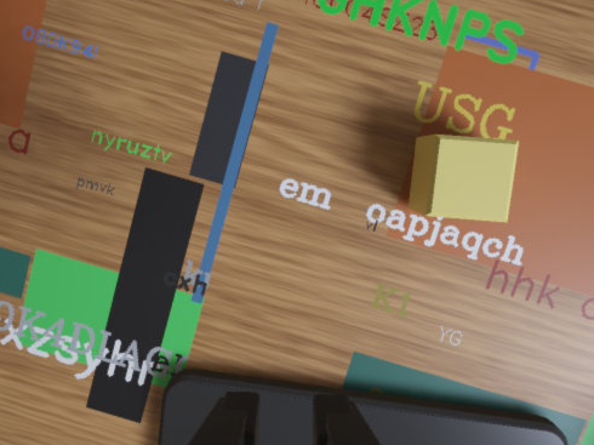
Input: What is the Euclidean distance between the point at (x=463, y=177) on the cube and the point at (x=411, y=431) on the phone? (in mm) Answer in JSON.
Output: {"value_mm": 88}
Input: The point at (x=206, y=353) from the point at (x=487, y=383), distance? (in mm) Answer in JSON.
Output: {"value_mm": 100}
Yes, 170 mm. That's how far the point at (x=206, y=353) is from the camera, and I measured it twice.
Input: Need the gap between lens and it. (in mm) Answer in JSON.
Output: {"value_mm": 170}
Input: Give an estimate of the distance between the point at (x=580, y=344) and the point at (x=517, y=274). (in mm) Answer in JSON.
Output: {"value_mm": 34}
